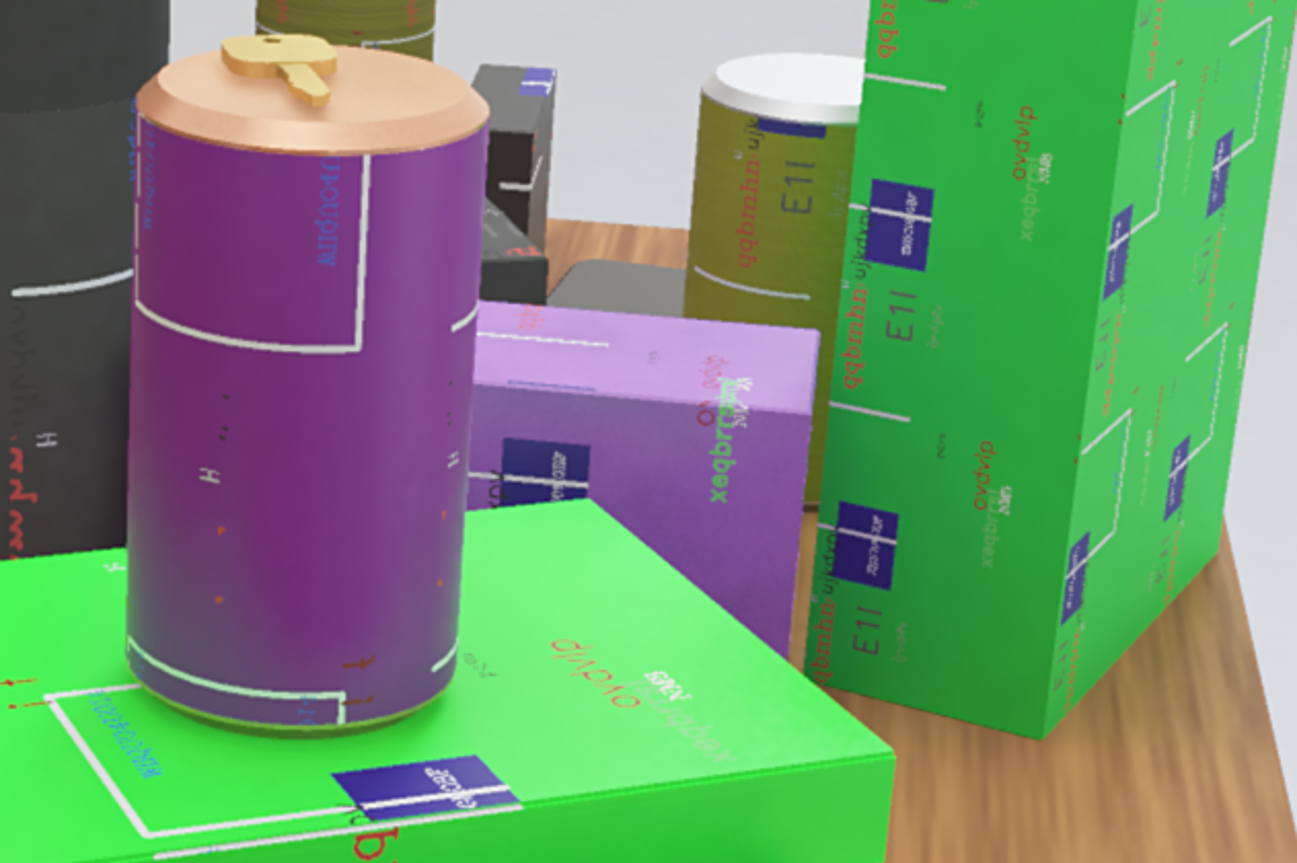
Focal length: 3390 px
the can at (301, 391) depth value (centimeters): 62
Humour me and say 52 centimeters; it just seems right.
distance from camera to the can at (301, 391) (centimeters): 62
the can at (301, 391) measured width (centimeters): 6
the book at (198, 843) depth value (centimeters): 61
